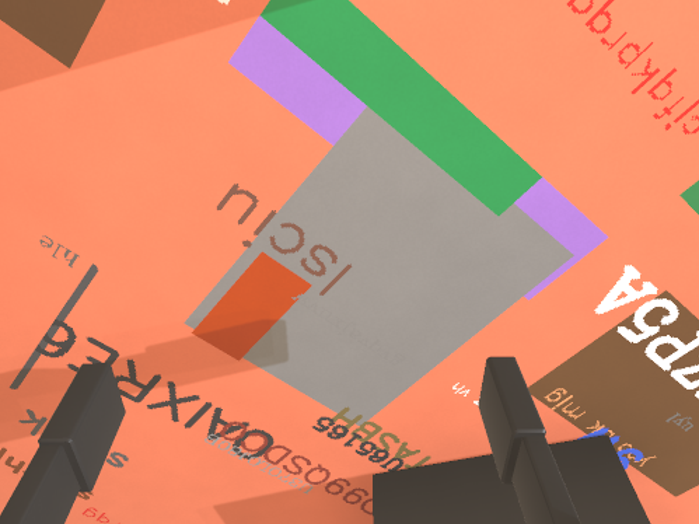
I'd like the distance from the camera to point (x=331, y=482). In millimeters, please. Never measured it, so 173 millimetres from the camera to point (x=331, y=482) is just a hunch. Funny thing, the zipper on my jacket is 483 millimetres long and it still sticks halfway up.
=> 221 millimetres
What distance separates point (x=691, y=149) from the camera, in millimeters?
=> 143 millimetres
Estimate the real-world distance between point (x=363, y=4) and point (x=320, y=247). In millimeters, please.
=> 67 millimetres
